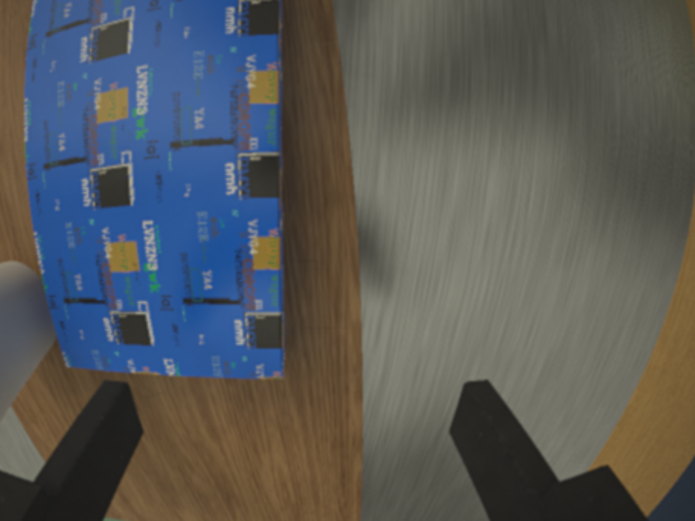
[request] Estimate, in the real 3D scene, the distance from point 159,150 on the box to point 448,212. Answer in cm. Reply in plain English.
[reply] They're about 12.2 cm apart.
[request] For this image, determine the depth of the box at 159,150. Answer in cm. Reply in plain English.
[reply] The camera is 10.7 cm from the box at 159,150.
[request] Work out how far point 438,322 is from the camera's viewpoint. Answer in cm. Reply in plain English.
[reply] 16.8 cm from the camera.
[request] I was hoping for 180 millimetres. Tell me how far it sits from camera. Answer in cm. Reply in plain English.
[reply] I'd say 16.8 cm.
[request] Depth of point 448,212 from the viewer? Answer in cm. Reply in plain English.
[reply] The depth is 15.4 cm.
